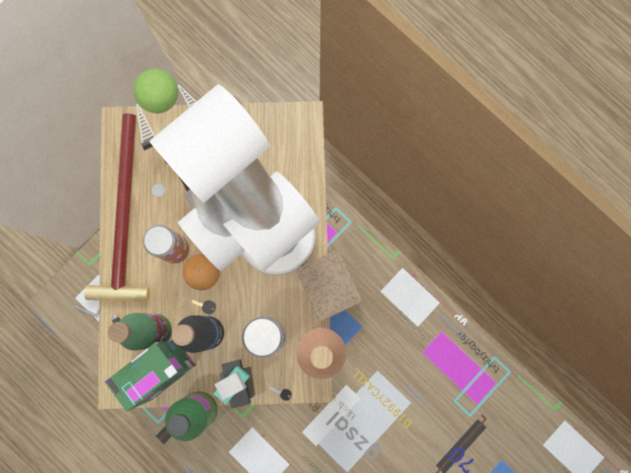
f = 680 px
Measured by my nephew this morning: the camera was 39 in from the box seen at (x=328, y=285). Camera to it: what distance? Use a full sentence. The box seen at (x=328, y=285) sits 39 in from the camera.
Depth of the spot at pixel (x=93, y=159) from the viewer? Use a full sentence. The distance from the camera to the spot at pixel (x=93, y=159) is 59.1 in.
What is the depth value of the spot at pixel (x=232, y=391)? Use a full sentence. The distance between the lens and the spot at pixel (x=232, y=391) is 36.2 in.
